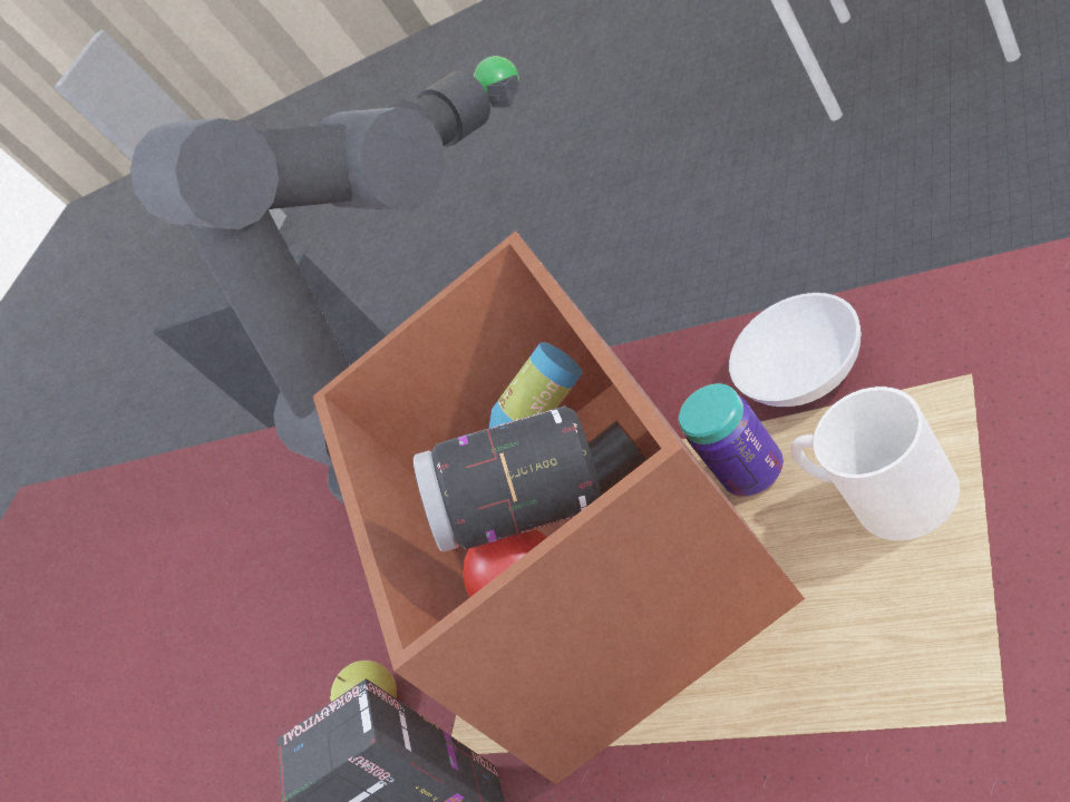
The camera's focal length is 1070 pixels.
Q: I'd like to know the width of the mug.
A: 85 mm
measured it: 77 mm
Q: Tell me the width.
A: 77 mm
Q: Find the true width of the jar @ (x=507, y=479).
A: 75 mm
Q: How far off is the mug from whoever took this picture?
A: 808 mm
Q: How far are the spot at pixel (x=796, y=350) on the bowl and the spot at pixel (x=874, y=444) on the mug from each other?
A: 158 mm
